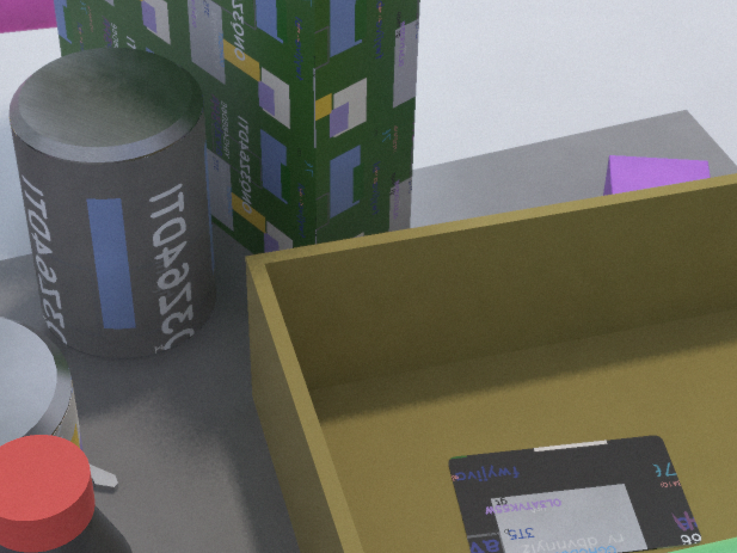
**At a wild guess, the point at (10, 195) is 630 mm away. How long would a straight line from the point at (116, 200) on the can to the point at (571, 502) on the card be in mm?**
205 mm

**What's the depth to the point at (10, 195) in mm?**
719 mm

